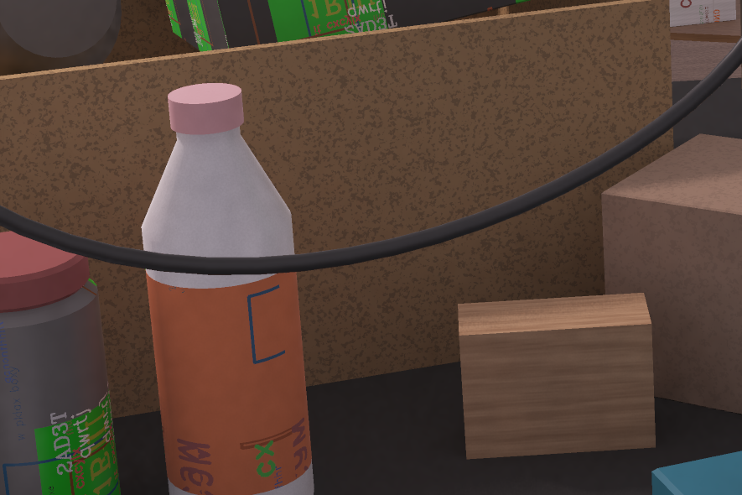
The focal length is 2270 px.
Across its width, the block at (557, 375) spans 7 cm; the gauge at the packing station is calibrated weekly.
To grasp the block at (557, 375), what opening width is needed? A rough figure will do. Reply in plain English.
For the block at (557, 375), the width is 7 cm.
